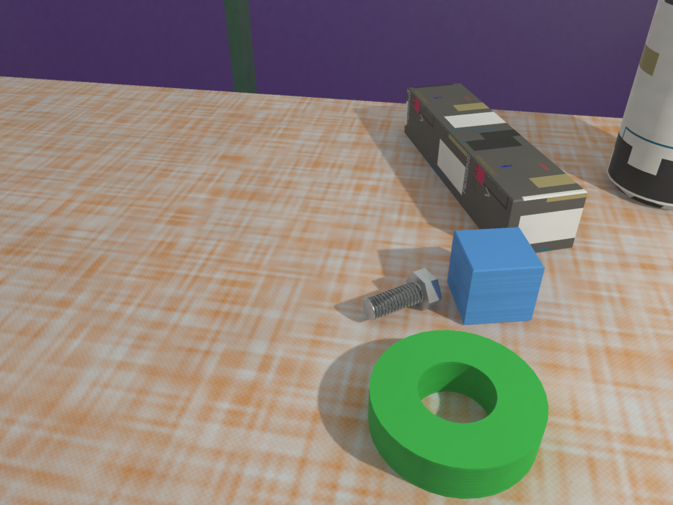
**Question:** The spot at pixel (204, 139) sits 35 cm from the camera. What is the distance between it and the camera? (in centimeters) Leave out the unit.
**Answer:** 35

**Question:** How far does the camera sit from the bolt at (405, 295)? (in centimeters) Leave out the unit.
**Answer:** 21

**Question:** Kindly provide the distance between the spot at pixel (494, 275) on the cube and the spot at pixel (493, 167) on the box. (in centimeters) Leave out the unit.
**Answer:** 7

